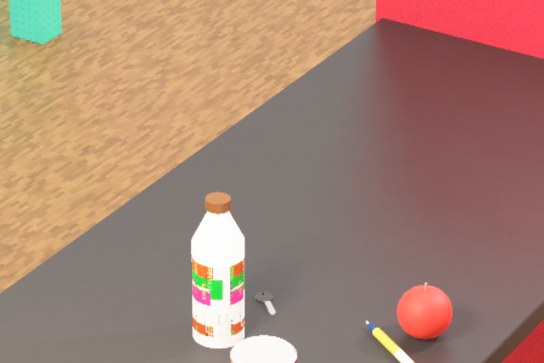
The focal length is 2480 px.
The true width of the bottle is 0.06 meters.
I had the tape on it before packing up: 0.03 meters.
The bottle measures 0.03 meters across.
